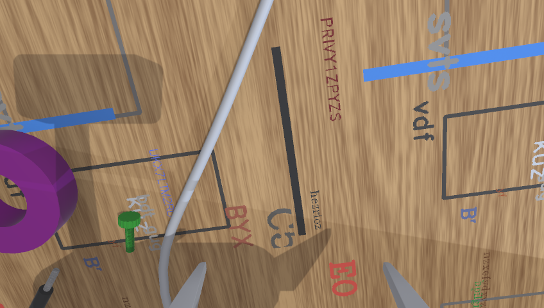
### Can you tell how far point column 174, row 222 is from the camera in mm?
208

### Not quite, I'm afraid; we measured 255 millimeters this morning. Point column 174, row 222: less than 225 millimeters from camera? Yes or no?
No.

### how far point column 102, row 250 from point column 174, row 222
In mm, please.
65

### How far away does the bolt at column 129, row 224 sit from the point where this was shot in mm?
247

